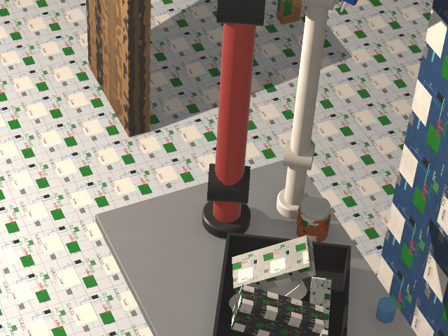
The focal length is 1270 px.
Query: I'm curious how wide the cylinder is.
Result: 0.04 m
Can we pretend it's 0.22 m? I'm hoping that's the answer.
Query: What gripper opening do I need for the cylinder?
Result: 0.04 m
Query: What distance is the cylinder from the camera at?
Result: 2.96 m
